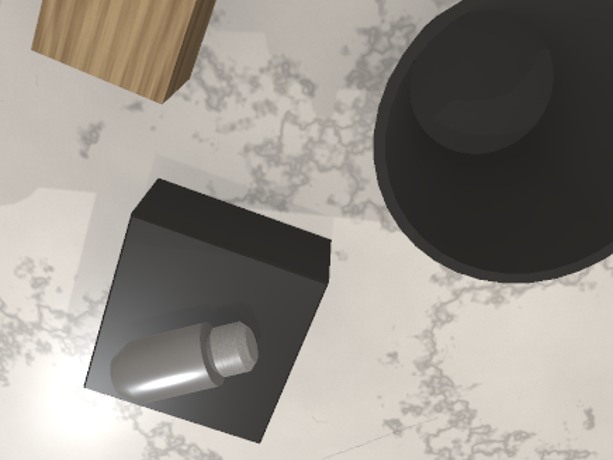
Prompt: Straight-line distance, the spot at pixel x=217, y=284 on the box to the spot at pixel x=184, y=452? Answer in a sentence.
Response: Measured point to point, the spot at pixel x=217, y=284 on the box and the spot at pixel x=184, y=452 are 11.5 centimetres apart.

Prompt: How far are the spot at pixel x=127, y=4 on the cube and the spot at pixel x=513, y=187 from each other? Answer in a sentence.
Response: Measured in 3D, the distance from the spot at pixel x=127, y=4 on the cube to the spot at pixel x=513, y=187 is 13.1 centimetres.

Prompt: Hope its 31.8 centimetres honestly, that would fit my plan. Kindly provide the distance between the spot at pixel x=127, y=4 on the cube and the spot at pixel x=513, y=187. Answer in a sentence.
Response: Measured in 3D, the distance from the spot at pixel x=127, y=4 on the cube to the spot at pixel x=513, y=187 is 13.1 centimetres.

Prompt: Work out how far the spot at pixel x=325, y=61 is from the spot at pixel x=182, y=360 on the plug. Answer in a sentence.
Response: As the crow flies, the spot at pixel x=182, y=360 on the plug to the spot at pixel x=325, y=61 is 11.3 centimetres.

